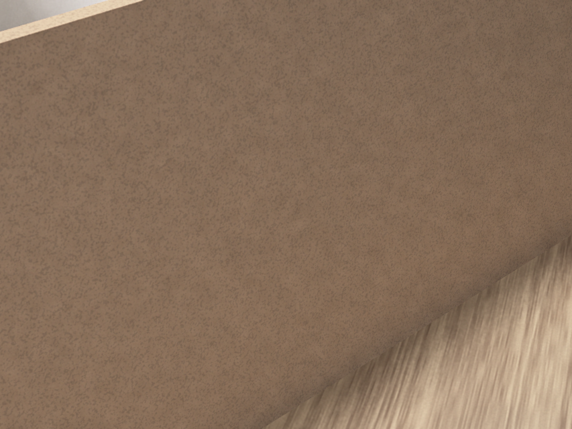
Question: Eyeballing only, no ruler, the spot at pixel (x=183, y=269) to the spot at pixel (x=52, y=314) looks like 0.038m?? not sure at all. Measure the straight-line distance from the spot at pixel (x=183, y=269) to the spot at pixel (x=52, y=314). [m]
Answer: 0.046m

